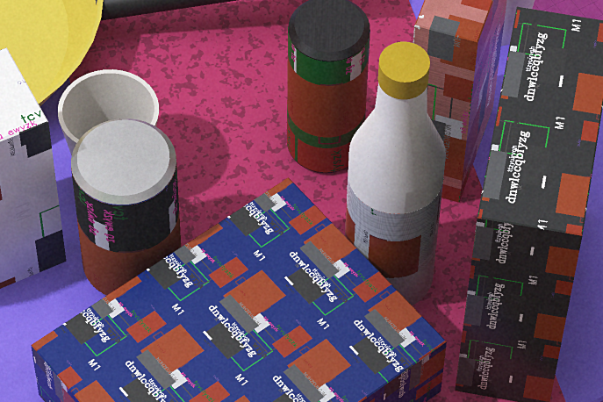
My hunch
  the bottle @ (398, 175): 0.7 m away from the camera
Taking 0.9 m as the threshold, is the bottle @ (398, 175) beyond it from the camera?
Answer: Yes.
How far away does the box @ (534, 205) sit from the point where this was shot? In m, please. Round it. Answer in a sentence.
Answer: The box @ (534, 205) has a depth from the camera of 1.4 m.
